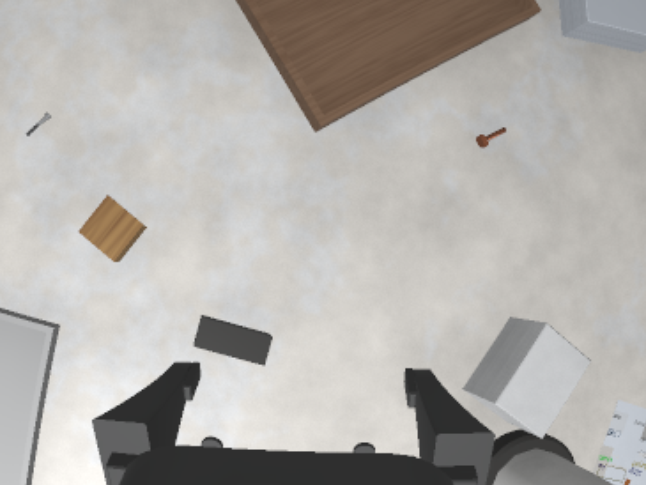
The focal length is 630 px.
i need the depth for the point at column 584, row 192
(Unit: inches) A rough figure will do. 18 inches
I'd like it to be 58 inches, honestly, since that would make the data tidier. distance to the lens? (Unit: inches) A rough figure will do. 18 inches
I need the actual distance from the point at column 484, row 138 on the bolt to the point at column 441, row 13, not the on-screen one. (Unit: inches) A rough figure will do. 4 inches
